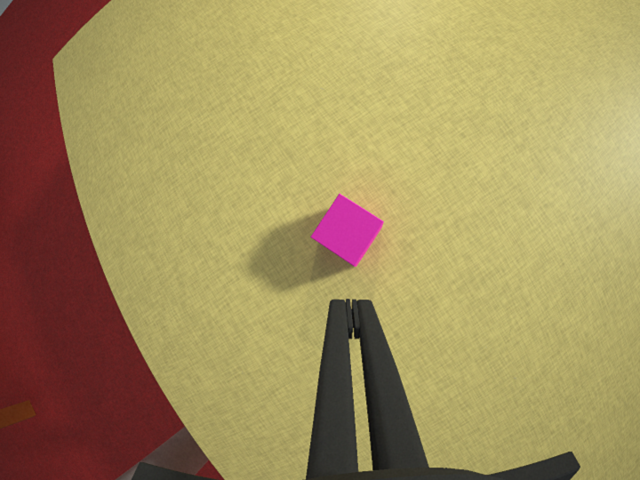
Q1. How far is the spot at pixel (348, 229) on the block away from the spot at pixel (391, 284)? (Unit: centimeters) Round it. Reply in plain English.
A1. I'd say 6 cm.

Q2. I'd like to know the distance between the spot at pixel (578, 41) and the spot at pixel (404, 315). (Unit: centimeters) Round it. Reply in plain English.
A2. Looks like 37 cm.

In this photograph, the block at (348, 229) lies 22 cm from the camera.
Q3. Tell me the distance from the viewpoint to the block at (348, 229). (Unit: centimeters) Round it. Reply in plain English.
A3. 22 cm, as you mentioned.

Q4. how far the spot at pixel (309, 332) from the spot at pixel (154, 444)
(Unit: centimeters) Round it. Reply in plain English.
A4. I get 123 cm.

